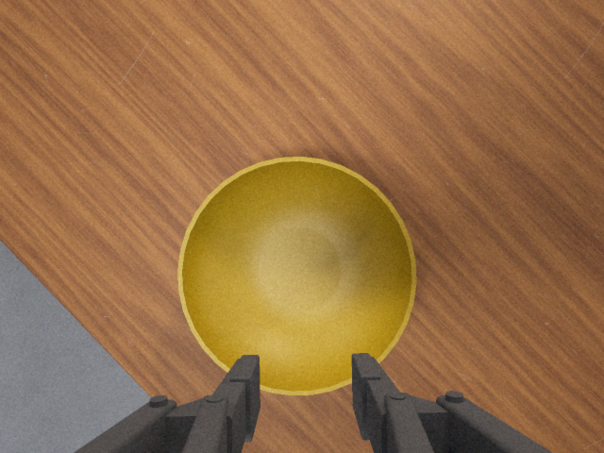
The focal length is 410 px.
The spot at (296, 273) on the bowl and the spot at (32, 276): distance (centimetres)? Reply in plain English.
I'd say 100.6 cm.

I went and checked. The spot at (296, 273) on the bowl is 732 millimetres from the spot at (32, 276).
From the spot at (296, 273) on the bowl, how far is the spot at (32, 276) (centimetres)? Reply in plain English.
Using the given value, 73.2 cm.

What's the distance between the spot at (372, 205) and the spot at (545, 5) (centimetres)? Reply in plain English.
I get 14.5 cm.

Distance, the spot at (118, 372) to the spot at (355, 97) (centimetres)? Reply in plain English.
It comes to 72.6 cm.

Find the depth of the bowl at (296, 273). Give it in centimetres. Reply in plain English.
Depth: 22.6 cm.

